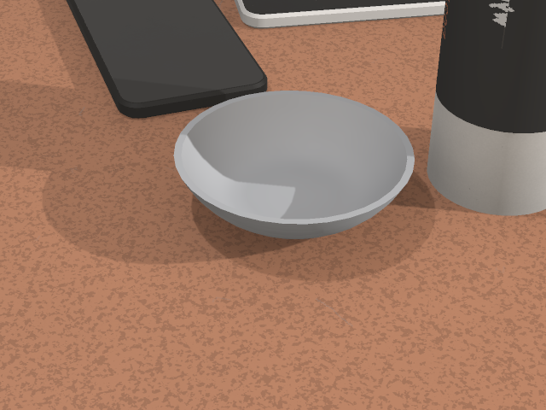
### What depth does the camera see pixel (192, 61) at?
Approximately 56 centimetres

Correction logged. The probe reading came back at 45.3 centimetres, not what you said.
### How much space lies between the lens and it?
45.3 centimetres

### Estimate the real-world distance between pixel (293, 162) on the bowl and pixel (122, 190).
Approximately 6 centimetres

